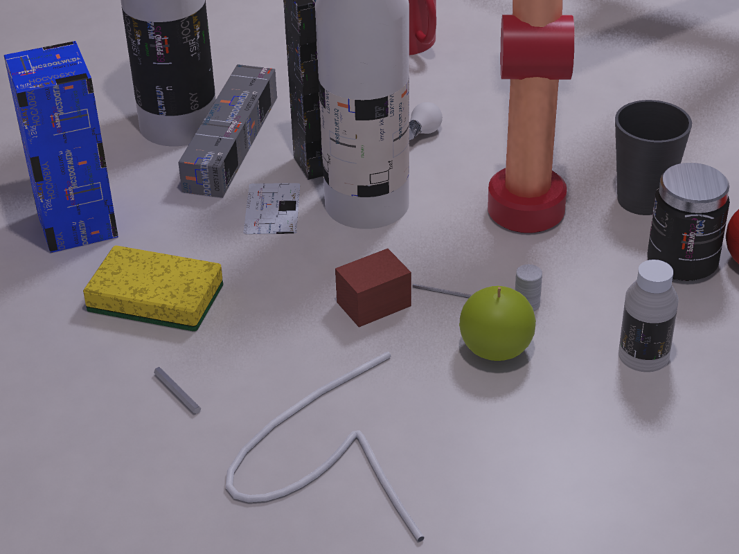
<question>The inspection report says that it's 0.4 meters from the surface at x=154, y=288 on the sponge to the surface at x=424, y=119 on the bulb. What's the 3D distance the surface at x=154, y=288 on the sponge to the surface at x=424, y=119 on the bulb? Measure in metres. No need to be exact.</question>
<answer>Based on your figure, 0.4 meters.</answer>
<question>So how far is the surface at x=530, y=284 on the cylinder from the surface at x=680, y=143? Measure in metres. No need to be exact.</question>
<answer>0.2 meters</answer>
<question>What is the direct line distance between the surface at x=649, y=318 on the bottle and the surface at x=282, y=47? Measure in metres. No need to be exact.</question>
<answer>0.7 meters</answer>
